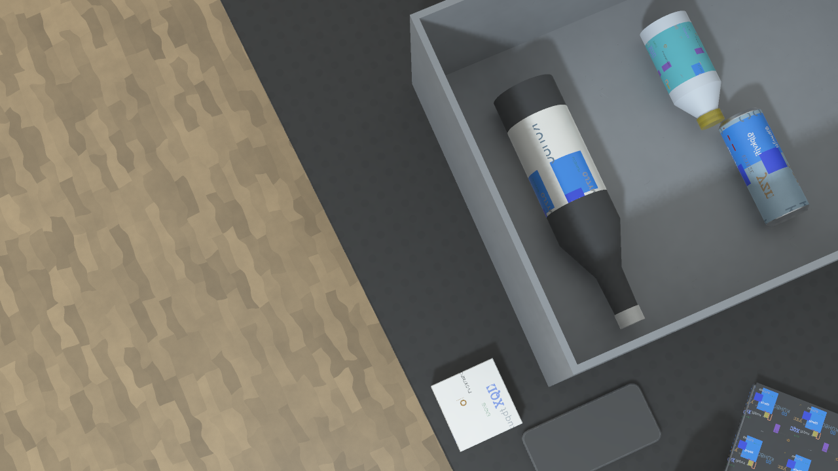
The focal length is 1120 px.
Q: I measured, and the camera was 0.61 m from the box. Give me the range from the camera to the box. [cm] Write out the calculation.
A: Depth = 61.0 cm (as stated)
No estimate is needed, so the answer is 61.0 cm.
